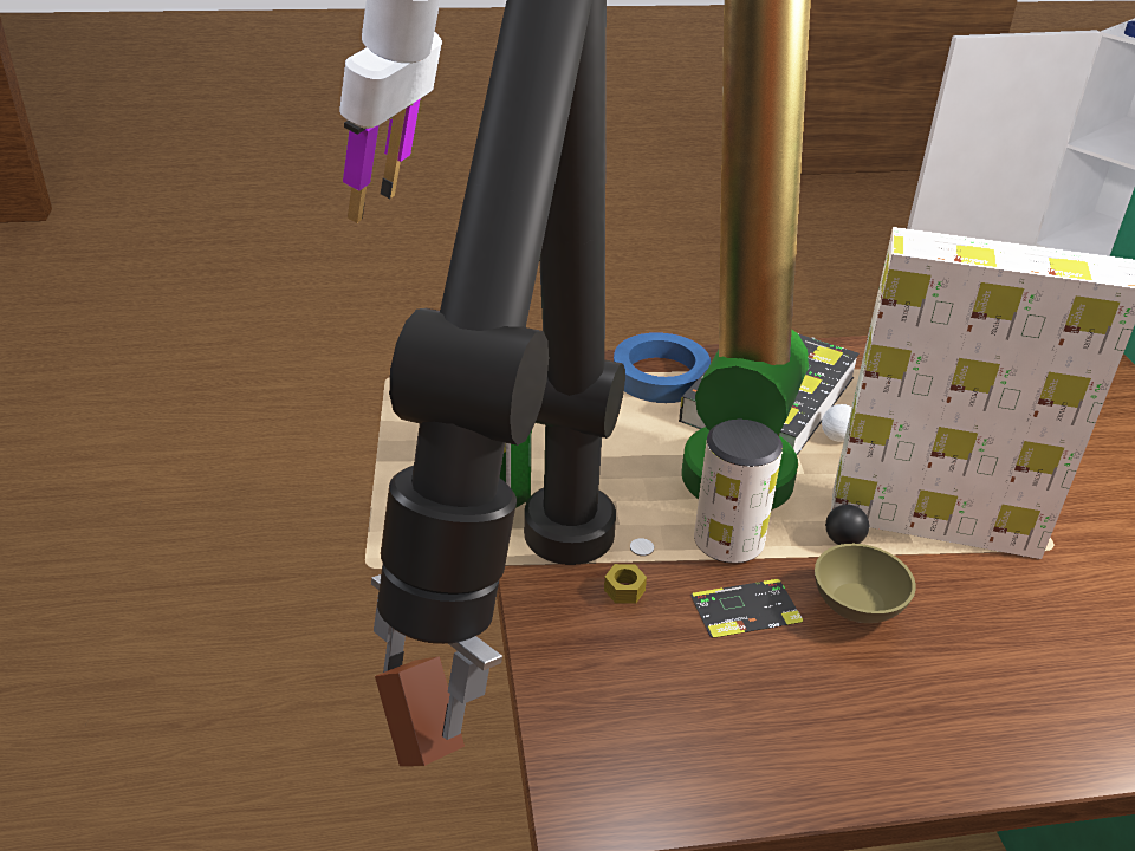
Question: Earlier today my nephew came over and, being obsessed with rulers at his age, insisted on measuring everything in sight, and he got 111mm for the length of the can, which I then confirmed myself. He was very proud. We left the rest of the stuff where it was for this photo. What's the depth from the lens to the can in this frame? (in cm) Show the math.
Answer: Actual size = 11.1 cm (given)
Edges: (724, 562), (748, 420)
Apparent size = √((748 − 724)² + (562 − 420)²) = 144 px
Focal length ≈ 1090 px
Distance = focal length × actual size / apparent size = 1090 × 11.1 / 144 = 84.0 cm
